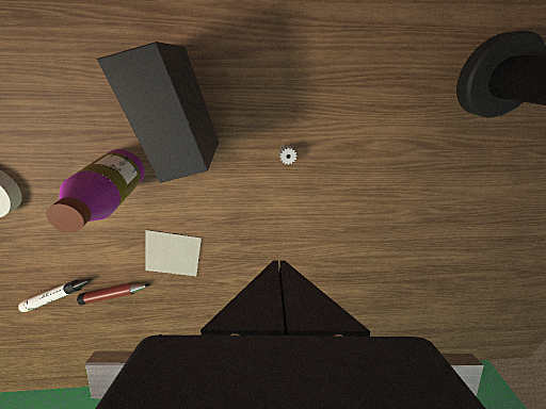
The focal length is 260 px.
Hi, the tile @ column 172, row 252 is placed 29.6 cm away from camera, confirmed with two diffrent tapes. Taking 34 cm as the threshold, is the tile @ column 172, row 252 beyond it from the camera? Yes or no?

no

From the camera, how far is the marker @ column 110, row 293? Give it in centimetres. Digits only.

30.6

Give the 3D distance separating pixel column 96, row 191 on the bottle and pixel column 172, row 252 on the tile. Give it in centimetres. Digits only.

13.2

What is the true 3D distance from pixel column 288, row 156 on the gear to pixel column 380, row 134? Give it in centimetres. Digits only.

9

